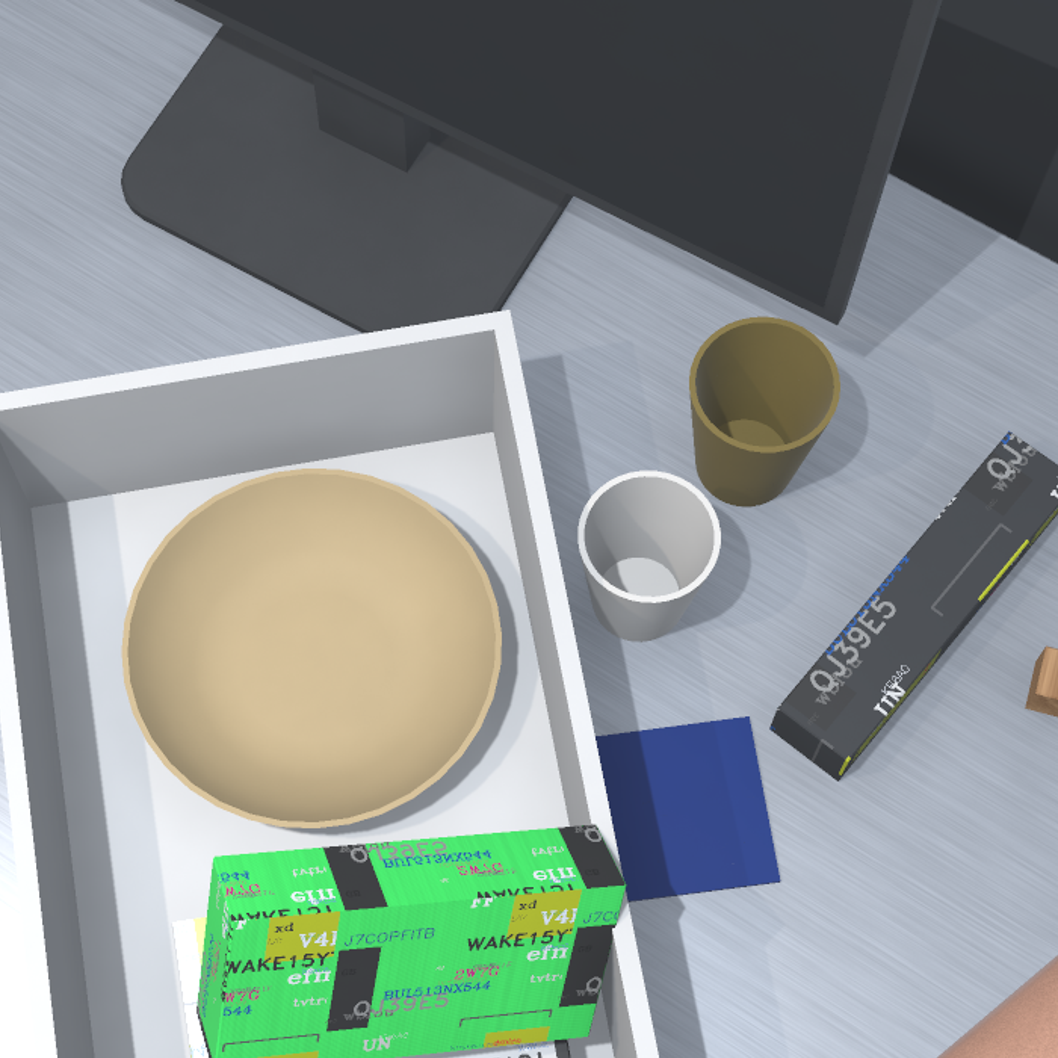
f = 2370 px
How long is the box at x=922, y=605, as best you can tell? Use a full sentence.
Along its longest axis, the box at x=922, y=605 measures 19.2 cm.
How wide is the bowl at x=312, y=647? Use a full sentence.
Width-wise, the bowl at x=312, y=647 comes in at 18.5 cm.
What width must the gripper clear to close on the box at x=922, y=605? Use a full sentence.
The box at x=922, y=605 measures 4.2 cm across.
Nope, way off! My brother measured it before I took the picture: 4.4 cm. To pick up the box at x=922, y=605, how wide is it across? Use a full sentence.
The box at x=922, y=605 measures 4.4 cm across.
